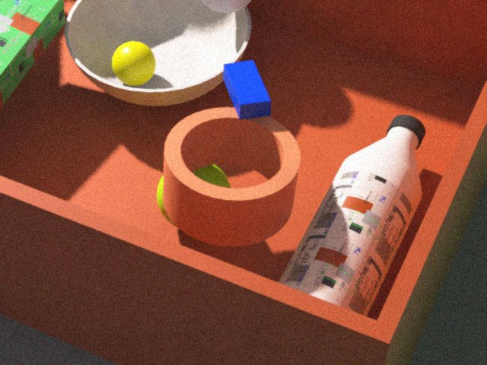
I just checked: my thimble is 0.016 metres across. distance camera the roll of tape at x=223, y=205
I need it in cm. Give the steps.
True size ≈ 9.6 cm
Endpoints: (164, 166), (295, 187)
Size in the image = √((295 - 164)² + (187 - 166)²) = 133 px
Focal length ≈ 1030 px
Depth = focal length × true size / size in the image = 1030 × 9.6 / 133 = 74.3 cm
